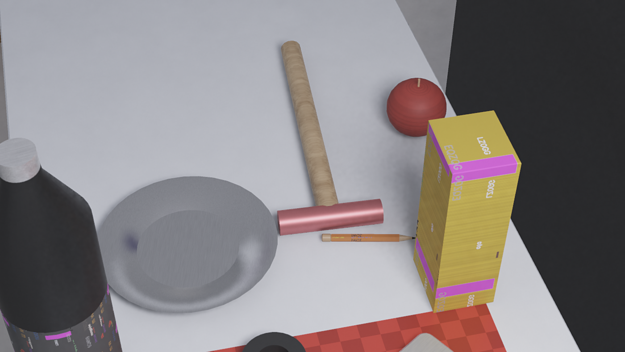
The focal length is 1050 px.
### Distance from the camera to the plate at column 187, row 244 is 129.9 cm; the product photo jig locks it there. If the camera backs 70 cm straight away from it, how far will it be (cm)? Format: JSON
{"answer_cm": 199.9}

